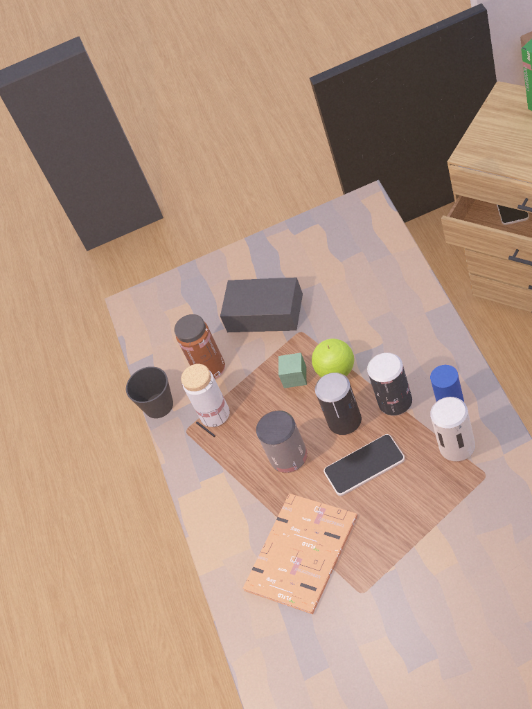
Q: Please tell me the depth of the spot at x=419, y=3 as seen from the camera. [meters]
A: ~4.49 metres
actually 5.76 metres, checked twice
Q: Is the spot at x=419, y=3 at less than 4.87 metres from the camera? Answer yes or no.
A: no
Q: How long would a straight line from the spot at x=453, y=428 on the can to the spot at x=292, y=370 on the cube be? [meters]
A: ~0.49 metres
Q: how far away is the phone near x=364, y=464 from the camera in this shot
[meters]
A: ~2.96 metres
